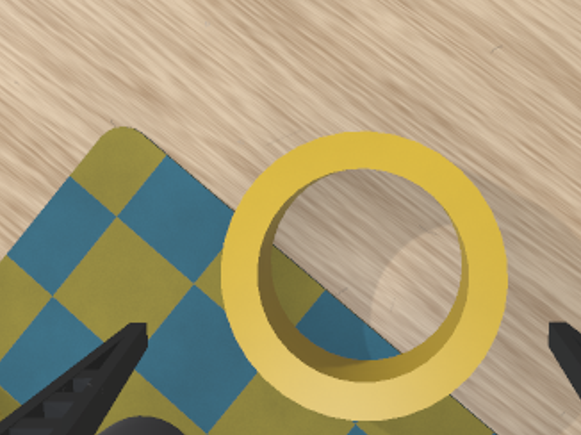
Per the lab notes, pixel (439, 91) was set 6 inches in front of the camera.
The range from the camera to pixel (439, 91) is 6 inches.
